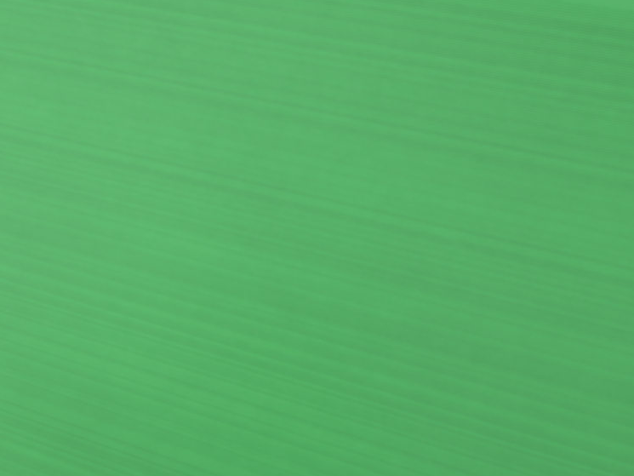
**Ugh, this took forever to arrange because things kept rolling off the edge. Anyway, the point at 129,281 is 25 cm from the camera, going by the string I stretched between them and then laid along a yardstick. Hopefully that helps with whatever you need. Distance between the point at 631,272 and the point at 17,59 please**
Straight line: 14.2 cm.

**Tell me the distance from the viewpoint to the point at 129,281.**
It's 25 cm, as stated.

